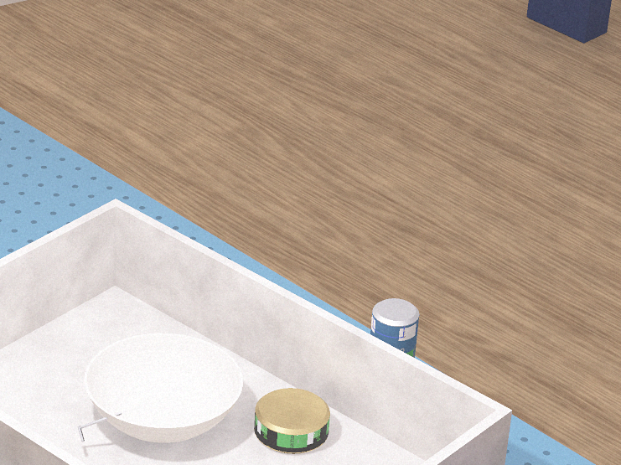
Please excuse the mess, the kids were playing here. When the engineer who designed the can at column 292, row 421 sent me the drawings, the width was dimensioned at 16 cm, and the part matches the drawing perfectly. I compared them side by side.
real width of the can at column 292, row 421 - 16 cm.
